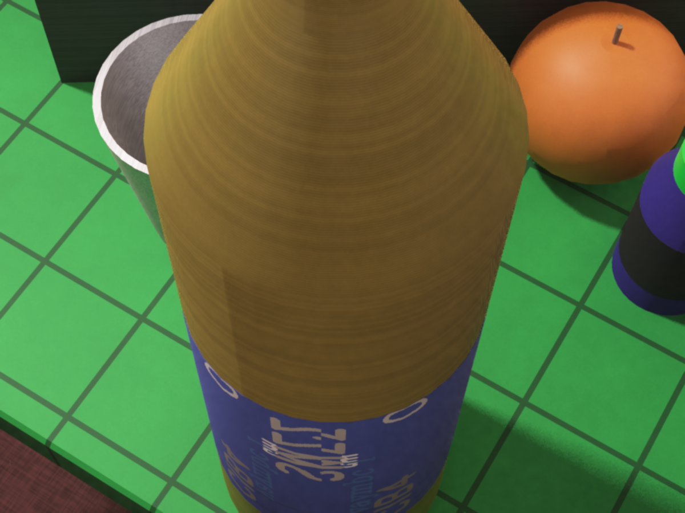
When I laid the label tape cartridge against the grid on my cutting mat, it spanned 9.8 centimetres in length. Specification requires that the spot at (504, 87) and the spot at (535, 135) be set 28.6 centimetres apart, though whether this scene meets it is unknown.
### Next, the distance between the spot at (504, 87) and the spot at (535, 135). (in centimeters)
Approx. 24.1 centimetres

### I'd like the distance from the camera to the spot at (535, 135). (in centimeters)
Approx. 51 centimetres

